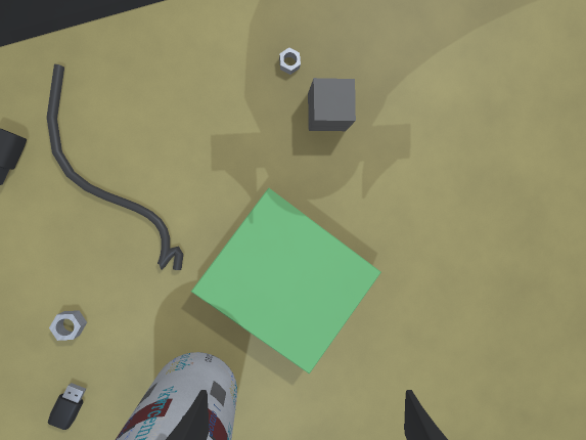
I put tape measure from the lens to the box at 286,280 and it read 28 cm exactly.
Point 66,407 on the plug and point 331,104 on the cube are 32 cm apart.
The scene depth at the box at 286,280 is 28 cm.
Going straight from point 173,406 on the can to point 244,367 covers 10 cm.
